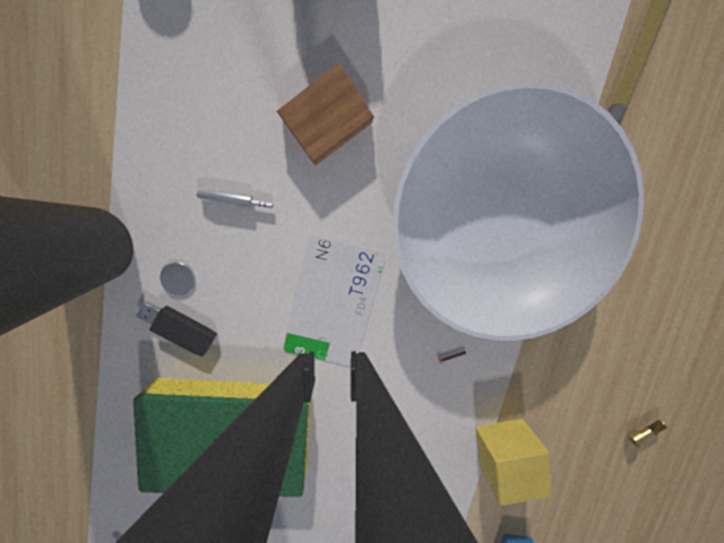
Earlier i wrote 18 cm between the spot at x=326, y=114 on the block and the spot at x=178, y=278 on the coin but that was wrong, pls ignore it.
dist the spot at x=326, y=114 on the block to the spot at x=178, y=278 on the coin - 15 cm
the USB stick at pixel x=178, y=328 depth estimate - 23 cm
